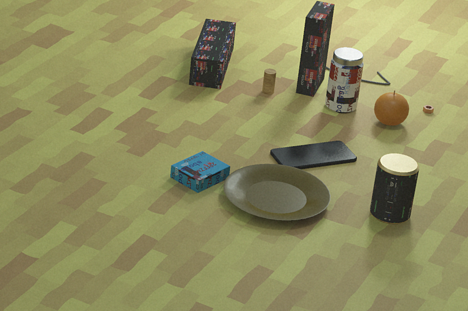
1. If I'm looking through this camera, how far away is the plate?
8.1 feet
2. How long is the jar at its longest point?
0.4 feet
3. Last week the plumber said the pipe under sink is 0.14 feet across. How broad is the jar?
0.2 feet
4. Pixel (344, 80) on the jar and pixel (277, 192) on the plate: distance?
1.2 feet
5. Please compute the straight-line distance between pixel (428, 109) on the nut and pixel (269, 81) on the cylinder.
1.1 feet
